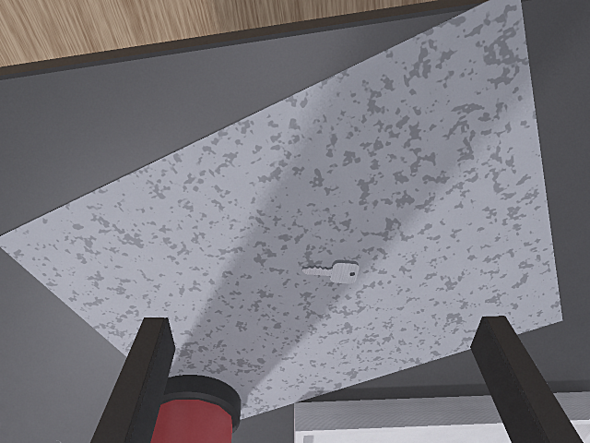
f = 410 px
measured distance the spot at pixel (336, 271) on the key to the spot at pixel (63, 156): 19 cm
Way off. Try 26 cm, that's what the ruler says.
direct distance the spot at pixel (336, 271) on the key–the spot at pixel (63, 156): 26 cm
